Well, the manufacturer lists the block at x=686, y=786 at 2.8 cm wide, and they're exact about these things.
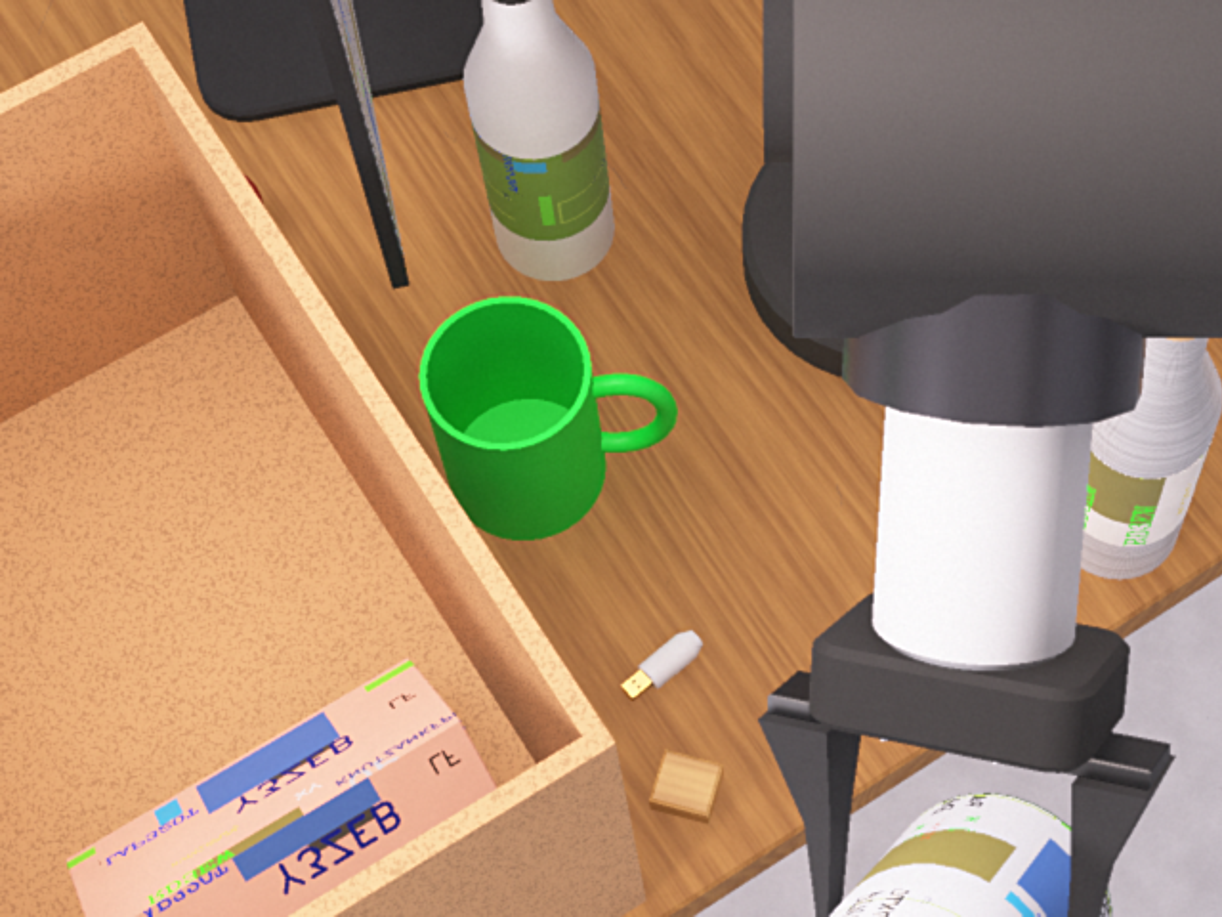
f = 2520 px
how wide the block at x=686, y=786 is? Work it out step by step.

Physical size ≈ 2.8 cm (your figure)
No estimate is needed, so the answer is 2.8 cm.
